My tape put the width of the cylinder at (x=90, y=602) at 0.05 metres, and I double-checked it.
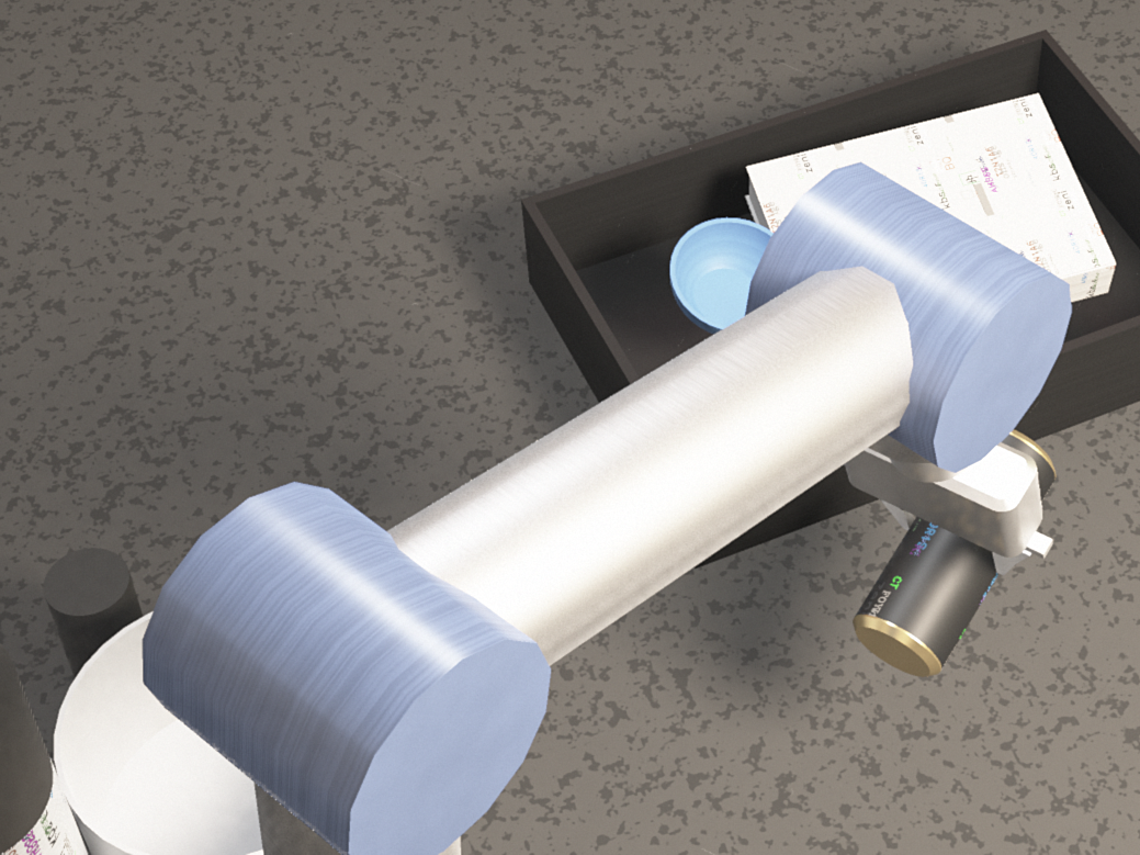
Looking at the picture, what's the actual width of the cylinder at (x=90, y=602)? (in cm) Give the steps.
True size = 5.0 cm, as given
There's nothing to calculate: the width is 5.0 cm.
